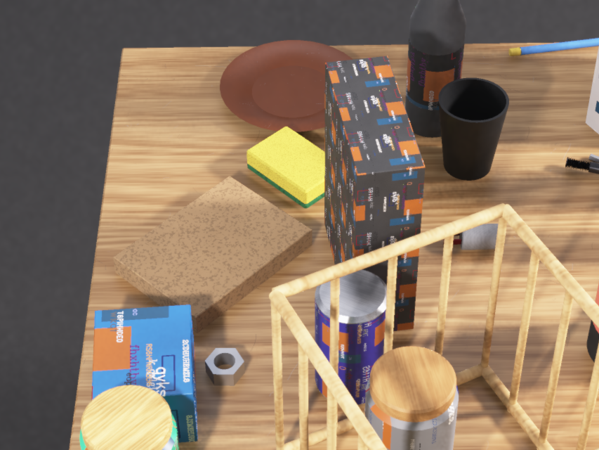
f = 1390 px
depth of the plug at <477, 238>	141.5 centimeters.
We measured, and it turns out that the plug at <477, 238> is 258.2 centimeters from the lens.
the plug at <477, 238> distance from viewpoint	258.2 centimeters.
